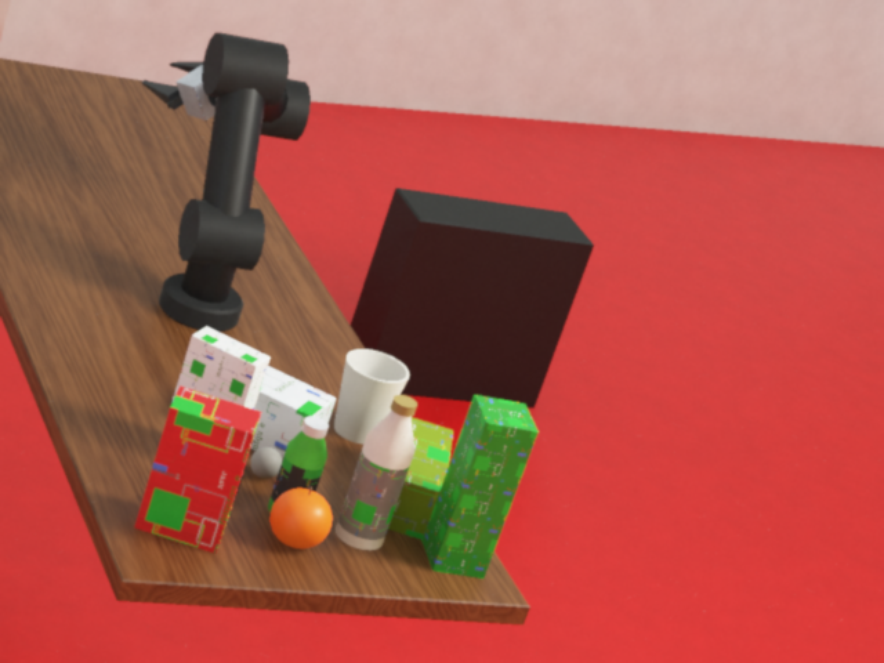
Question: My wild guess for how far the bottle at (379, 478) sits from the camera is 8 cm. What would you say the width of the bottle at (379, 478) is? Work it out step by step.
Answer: Depth ≈ 301.6 cm
Endpoints: (358, 464), (404, 479)
Size in pixels = √((404 - 358)² + (479 - 464)²) = 48 px
Focal length ≈ 2480 px
Physical size = depth · size in pixels / focal length = 301.6 · 48 / 2480 = 5.8 cm
